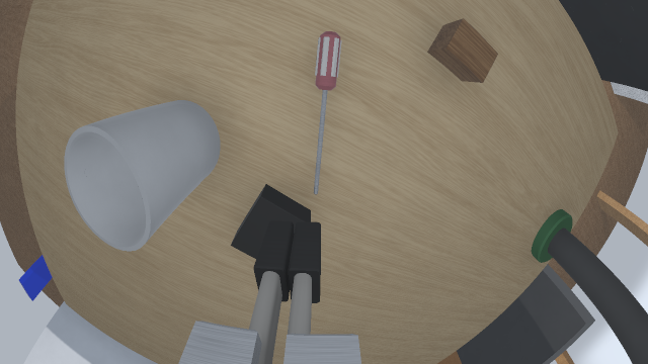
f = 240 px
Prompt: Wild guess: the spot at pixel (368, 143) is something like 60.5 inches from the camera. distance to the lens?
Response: 7.3 inches

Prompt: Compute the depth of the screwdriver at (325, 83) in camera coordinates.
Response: 5.9 inches

